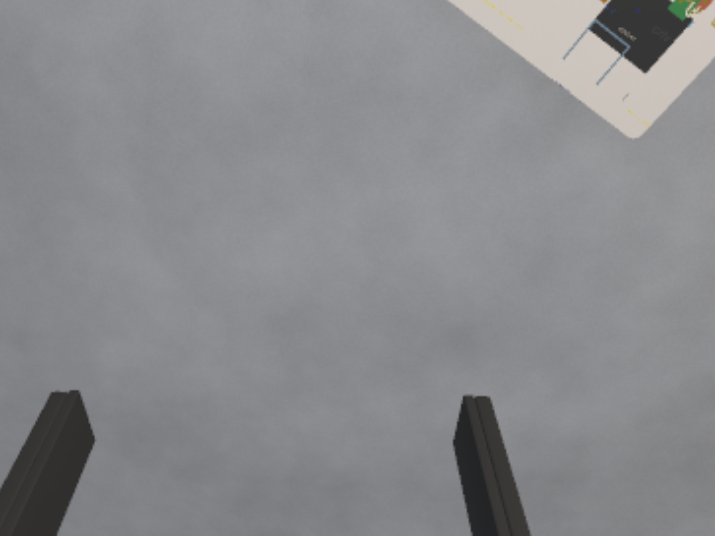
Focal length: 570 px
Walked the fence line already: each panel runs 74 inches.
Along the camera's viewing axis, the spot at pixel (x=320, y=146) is 8.2 inches out.
